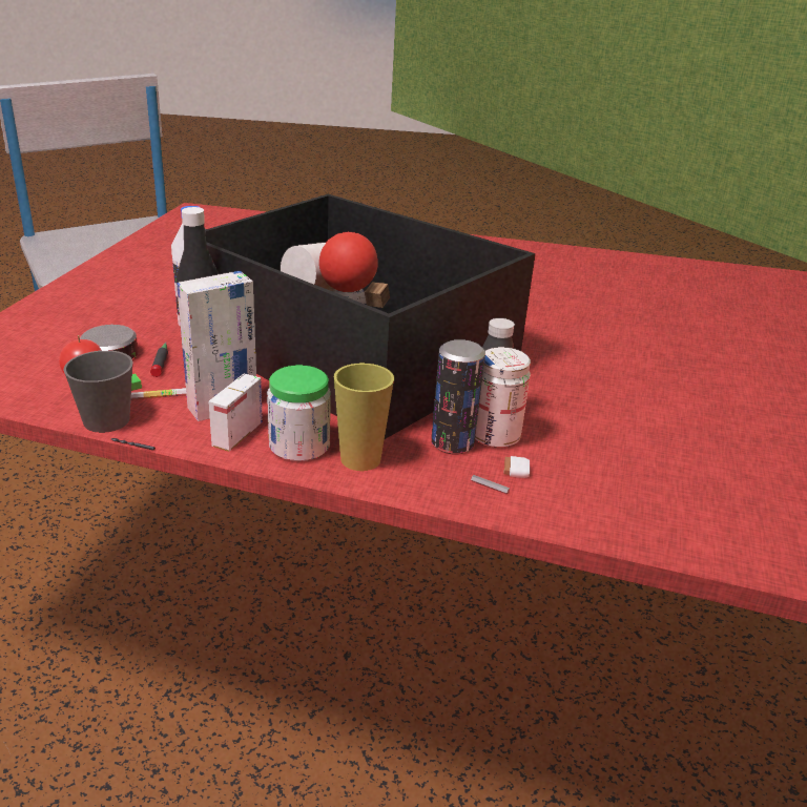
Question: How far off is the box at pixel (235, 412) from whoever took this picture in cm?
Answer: 101.1

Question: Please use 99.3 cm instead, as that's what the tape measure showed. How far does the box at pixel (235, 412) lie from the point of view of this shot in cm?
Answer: 99.3

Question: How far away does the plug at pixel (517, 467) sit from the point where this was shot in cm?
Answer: 94.7

